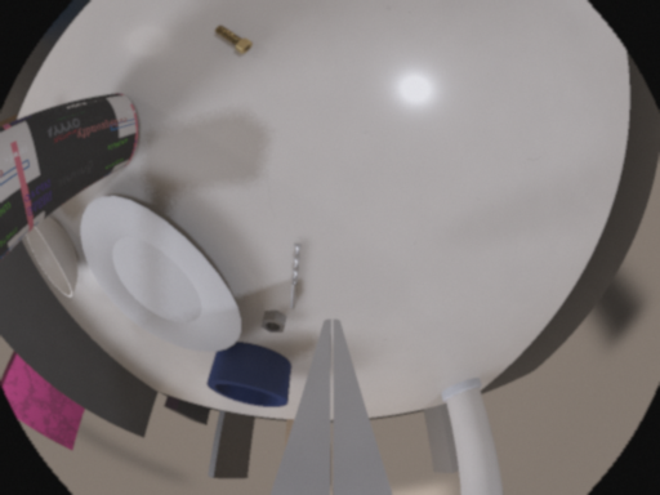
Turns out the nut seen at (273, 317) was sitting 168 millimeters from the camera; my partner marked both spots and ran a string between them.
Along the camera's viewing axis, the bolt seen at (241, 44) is 64 millimeters out.
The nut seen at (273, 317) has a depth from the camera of 168 millimeters.
